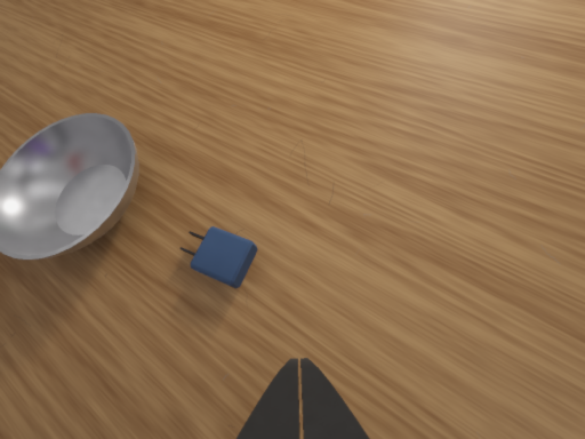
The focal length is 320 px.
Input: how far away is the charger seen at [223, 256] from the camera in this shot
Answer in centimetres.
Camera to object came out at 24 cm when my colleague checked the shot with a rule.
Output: 24
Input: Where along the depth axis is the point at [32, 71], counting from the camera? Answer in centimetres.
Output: 41.7
